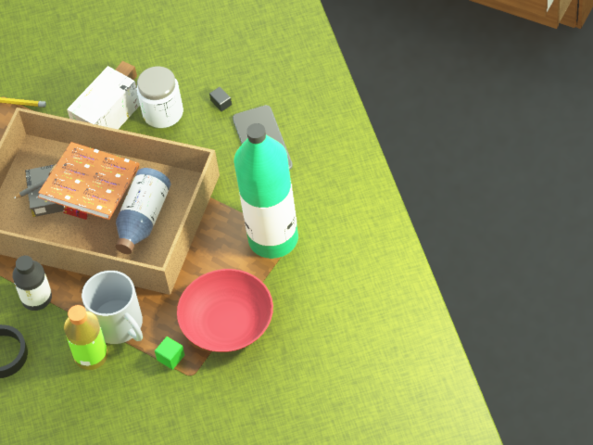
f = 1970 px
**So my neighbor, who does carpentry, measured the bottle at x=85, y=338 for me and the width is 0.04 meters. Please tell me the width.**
0.04 meters.

